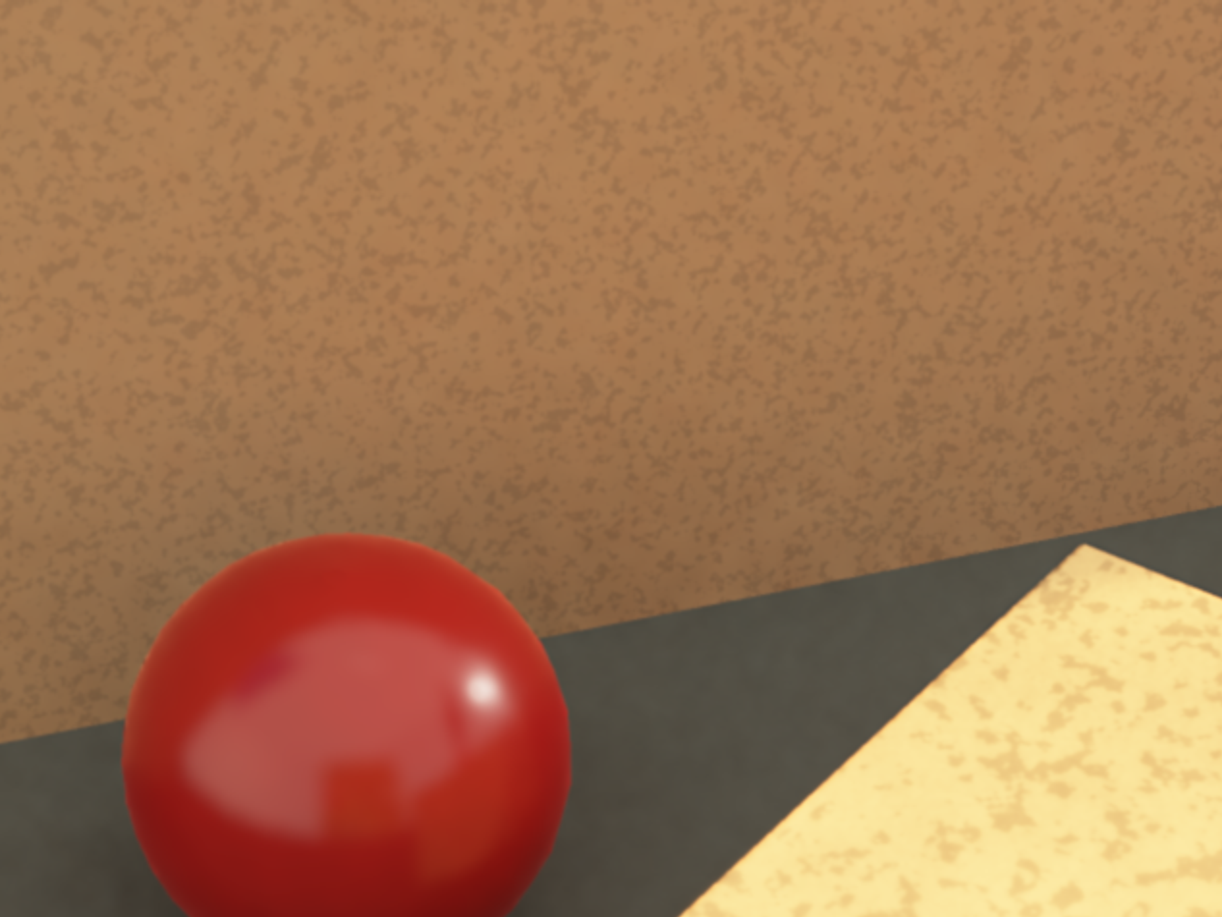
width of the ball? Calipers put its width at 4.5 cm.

4.5 cm.

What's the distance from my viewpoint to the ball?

33.4 cm.

